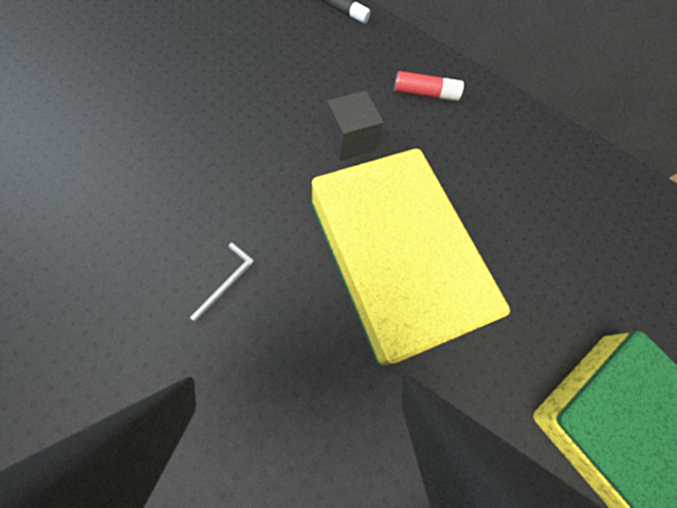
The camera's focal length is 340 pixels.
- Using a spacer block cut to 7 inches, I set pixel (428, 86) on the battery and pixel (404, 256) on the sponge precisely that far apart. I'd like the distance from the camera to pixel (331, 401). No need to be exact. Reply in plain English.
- Depth: 8 inches.
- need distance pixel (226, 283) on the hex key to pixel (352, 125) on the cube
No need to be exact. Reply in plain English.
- I get 6 inches.
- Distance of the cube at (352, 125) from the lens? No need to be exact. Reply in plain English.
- It's 10 inches away.
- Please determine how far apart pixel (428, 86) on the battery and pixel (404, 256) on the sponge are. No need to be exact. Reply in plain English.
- I get 7 inches.
